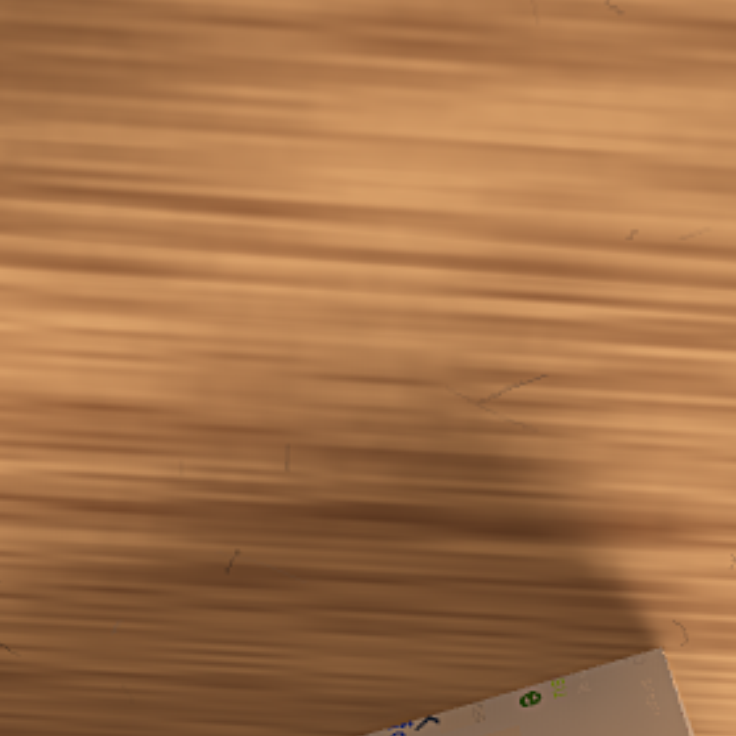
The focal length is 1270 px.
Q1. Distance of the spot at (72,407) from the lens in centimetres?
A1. 16.3cm

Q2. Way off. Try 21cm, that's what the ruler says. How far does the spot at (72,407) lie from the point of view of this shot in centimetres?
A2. 21cm

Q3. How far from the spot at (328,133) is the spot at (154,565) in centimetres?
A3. 8.5cm

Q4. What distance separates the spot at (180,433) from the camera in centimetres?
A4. 21.3cm

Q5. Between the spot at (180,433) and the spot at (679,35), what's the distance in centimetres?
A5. 9.9cm

